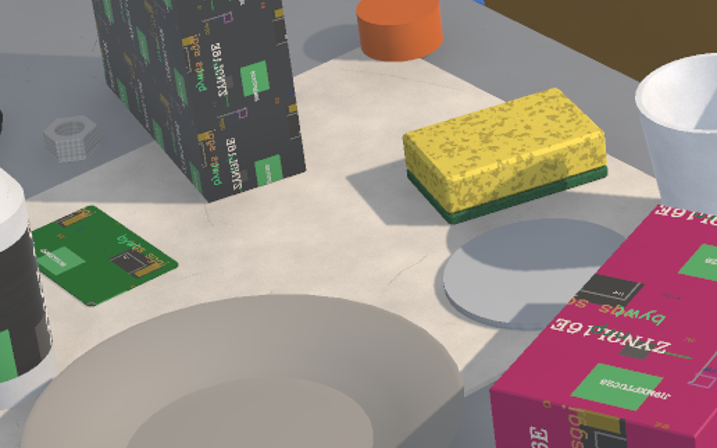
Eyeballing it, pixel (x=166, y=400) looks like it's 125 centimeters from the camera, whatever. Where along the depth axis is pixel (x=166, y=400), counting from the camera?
Roughly 145 centimeters
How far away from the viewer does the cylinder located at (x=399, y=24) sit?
Roughly 171 centimeters
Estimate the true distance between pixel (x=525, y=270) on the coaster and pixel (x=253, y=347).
Roughly 14 centimeters
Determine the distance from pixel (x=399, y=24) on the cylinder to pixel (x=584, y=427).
Roughly 45 centimeters
